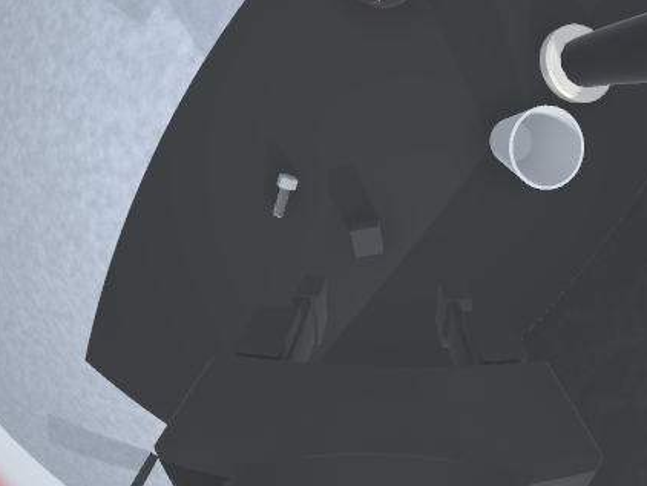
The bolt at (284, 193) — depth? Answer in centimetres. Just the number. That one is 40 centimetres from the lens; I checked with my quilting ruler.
40
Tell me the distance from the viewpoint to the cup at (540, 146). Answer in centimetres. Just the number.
32.7
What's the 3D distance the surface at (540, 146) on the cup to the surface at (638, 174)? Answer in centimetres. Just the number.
16.4
